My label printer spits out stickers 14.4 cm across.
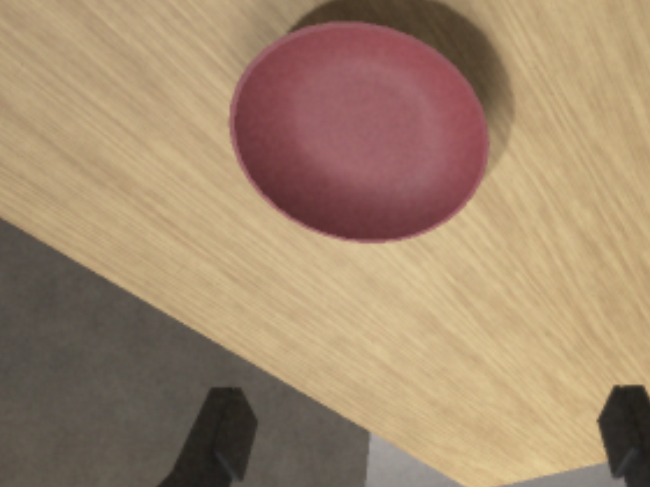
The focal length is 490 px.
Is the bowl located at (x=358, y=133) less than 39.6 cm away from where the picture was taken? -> Yes.
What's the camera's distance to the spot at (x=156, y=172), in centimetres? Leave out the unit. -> 36.9
